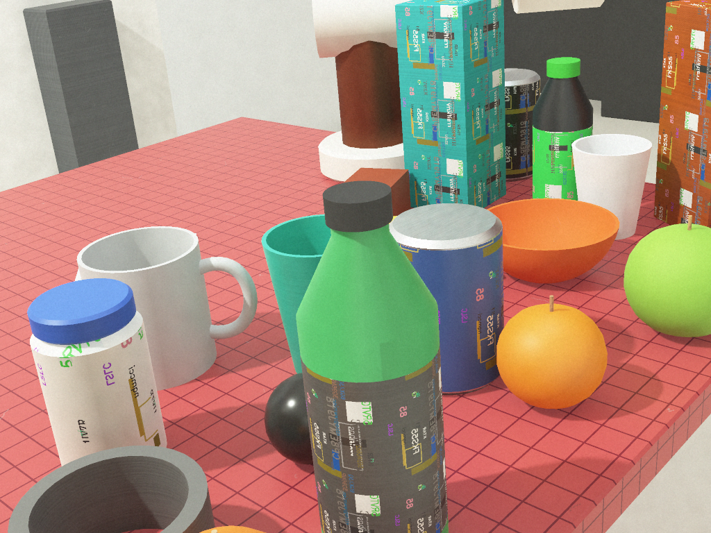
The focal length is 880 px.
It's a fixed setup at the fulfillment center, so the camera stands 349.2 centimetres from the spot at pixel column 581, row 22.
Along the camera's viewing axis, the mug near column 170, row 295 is 54.3 centimetres out.
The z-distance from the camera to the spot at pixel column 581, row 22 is 349.2 centimetres.
